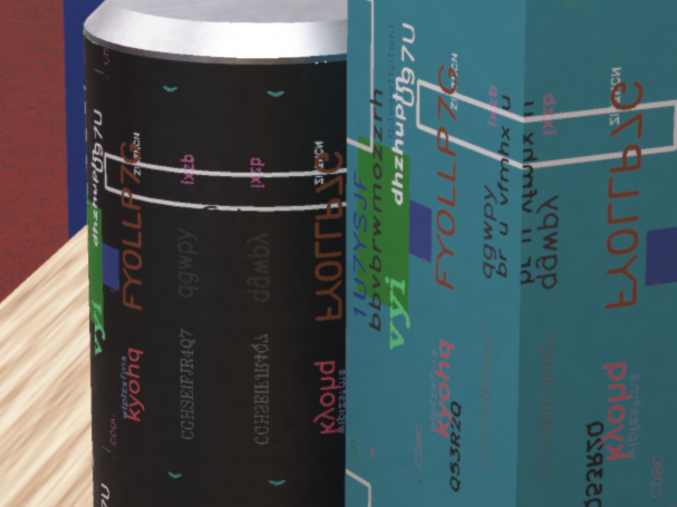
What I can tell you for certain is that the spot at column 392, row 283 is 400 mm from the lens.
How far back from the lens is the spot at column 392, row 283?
400 mm
